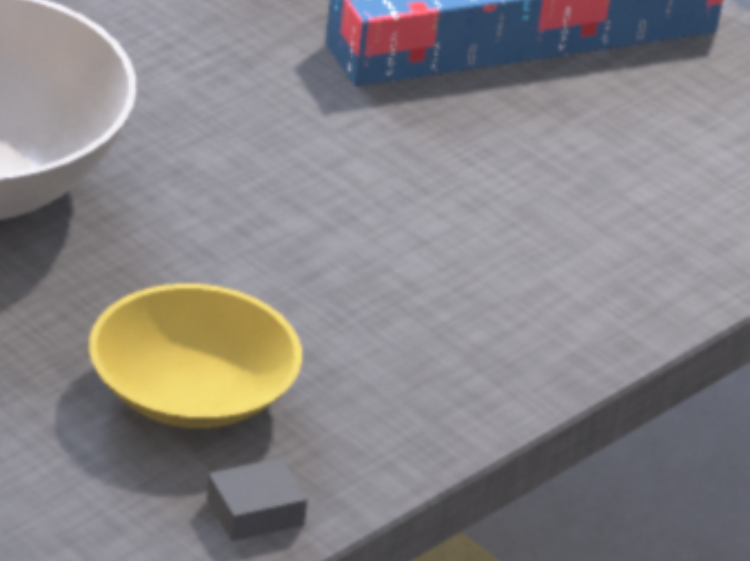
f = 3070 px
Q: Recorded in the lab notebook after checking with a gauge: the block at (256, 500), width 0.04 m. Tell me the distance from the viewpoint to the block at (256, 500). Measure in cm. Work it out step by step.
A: Real size = 4.0 cm (from the question)
Edge pixels: (213, 508), (300, 489)
Apparent size = √((300 - 213)² + (508 - 489)²) = 89 px
Distance from the camera = focal length · real size / apparent size = 3070 · 4.0 / 89 = 138.0 cm
